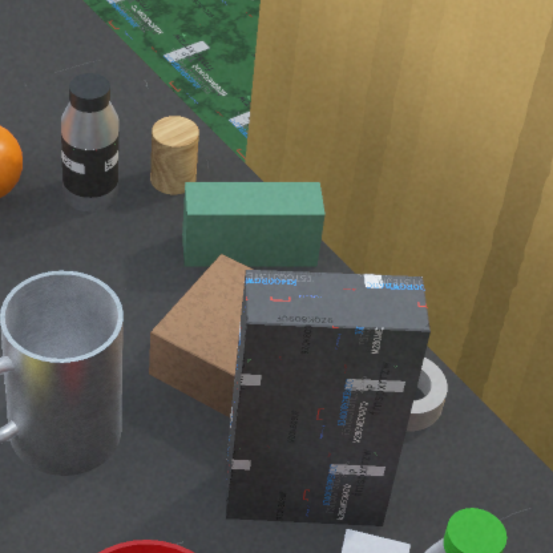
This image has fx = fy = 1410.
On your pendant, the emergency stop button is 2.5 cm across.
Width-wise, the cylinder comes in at 3.5 cm.
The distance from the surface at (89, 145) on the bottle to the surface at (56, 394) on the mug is 24.8 cm.
